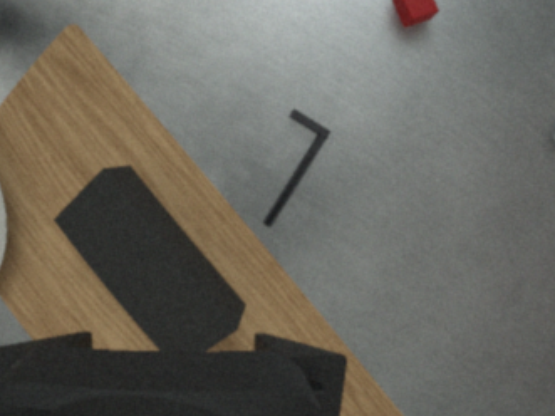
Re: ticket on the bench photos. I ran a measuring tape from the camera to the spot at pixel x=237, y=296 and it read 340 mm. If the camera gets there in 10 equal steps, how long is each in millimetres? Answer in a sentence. It works out to 34 mm.
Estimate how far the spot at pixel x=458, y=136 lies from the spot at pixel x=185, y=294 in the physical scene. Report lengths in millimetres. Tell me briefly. 252 mm
